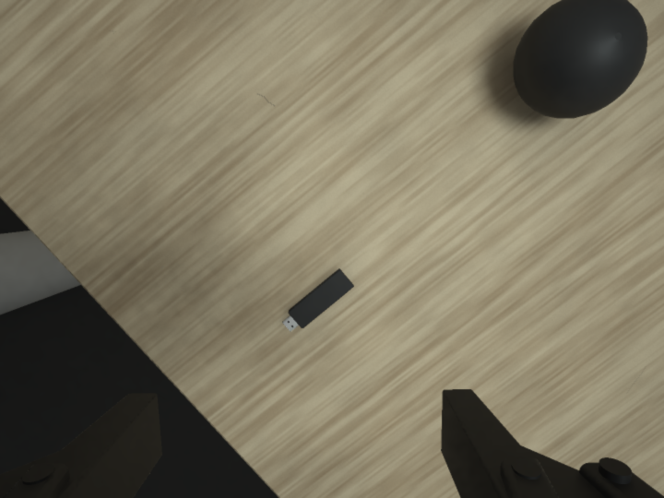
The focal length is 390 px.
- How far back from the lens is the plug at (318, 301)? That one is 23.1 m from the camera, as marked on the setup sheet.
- I think there's been a mix-up: it looks like 23.1 cm, not 23.1 m.
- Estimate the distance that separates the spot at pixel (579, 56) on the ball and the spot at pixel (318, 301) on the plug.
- 17.6 cm
